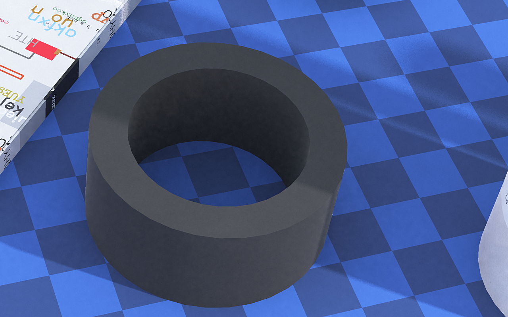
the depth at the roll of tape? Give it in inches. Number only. 24.7
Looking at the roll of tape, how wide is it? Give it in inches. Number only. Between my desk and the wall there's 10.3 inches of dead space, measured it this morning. 4.1
